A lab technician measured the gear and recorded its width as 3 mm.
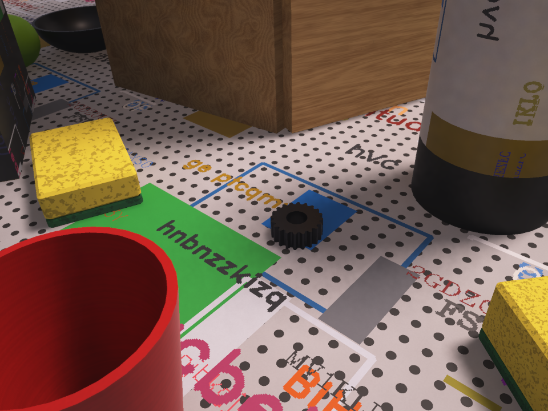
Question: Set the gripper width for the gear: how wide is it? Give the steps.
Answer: 3 mm can't be right, so I'll go by the picture.
Distance from the camera ≈ 27.5 cm
Endpoints: (270, 226), (322, 226)
Span in pixels = 322 − 270 = 52 px
Focal length ≈ 480 px
Actual span = distance from the camera × span in pixels / focal length = 27.5 × 52 / 480 = 3.0 cm
